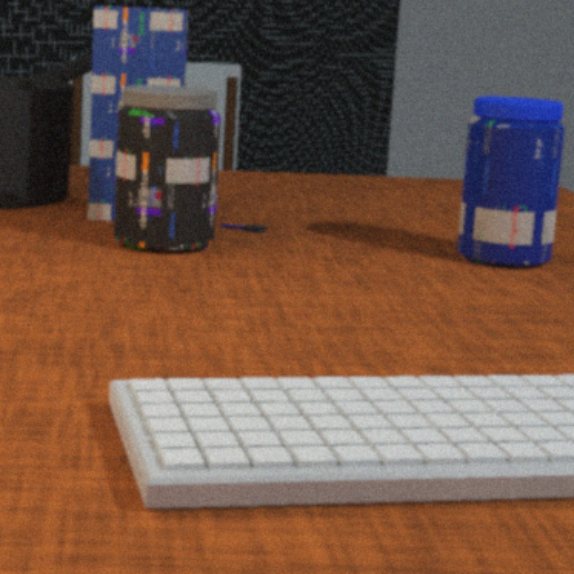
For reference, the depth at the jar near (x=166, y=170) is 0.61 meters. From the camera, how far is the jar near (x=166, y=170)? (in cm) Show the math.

Depth ≈ 61.0 cm (as stated)
So the depth is 61.0 cm.
